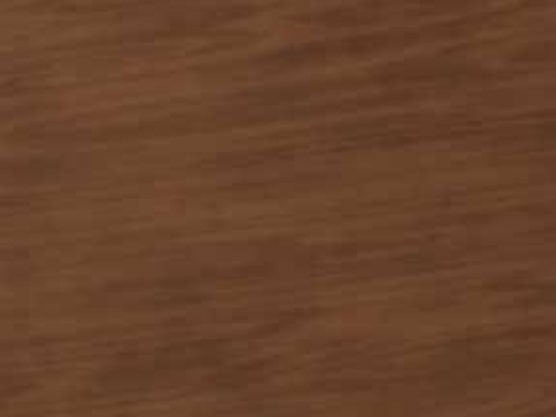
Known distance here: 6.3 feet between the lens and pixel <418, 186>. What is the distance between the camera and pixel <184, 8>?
6 feet
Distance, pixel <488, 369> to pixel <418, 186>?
0.6 feet
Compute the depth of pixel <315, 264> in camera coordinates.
6.4 feet
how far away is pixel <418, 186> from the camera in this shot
6.3 feet
